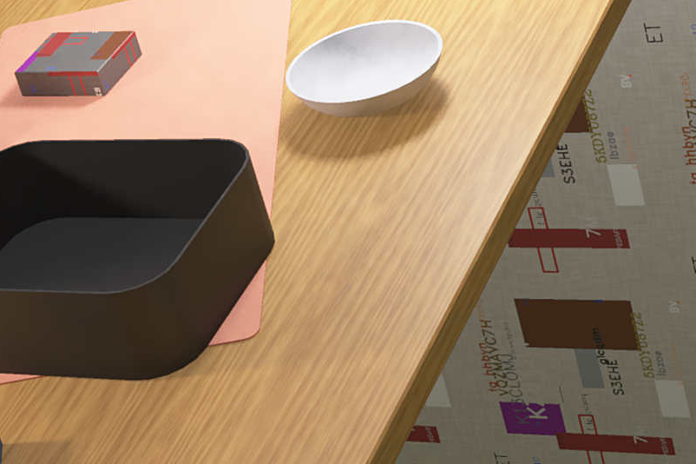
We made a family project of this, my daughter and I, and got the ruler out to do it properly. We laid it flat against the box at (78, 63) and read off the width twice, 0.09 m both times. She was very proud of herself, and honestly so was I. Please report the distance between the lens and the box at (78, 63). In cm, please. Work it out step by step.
Physical span ≈ 9.0 cm, as given
Edge pixels: (21, 65), (133, 63)
Span in pixels = √((133 − 21)² + (65 − 63)²) = 112 px
Focal length ≈ 2250 px
Depth = focal length × physical span / span in pixels = 2250 × 9.0 / 112 = 180.8 cm
